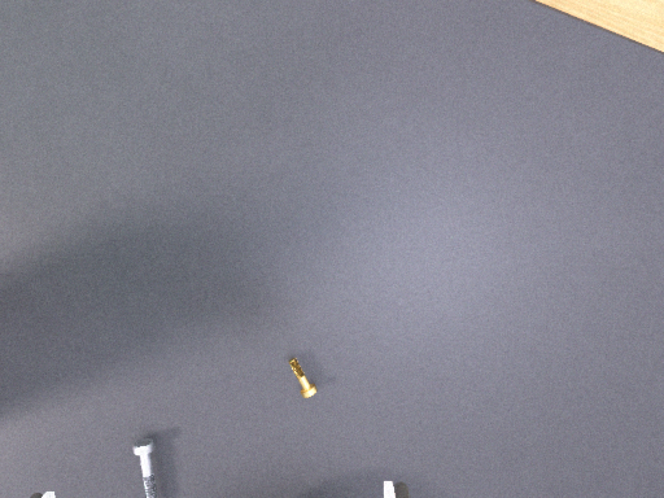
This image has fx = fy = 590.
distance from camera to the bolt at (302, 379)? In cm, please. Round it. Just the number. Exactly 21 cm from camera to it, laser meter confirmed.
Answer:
21
